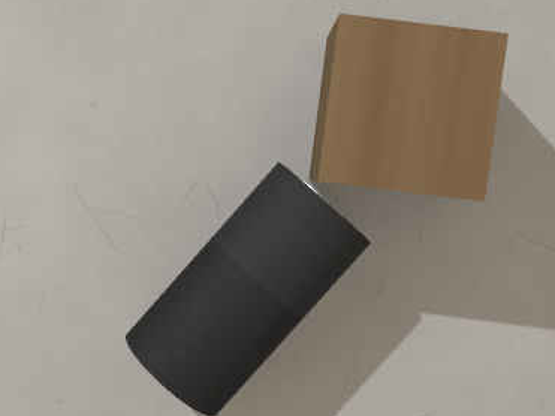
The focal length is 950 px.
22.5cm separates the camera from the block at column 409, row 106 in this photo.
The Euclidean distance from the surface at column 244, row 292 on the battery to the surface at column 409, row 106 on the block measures 5.9cm.
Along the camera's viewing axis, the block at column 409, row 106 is 22.5cm out.
